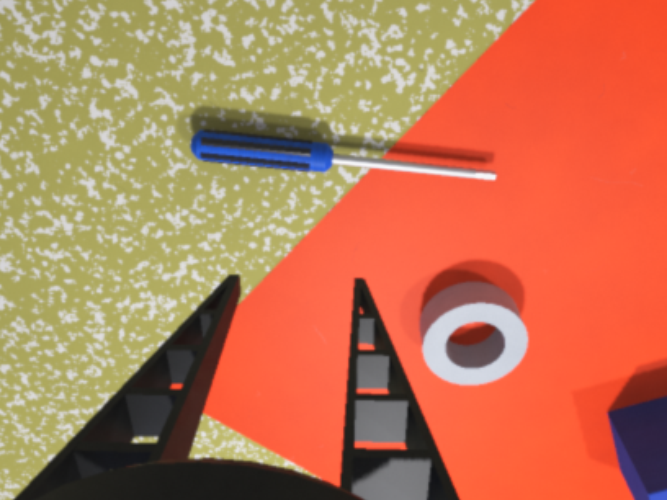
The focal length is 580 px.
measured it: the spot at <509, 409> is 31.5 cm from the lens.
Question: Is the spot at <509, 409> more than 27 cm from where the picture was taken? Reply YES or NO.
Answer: YES

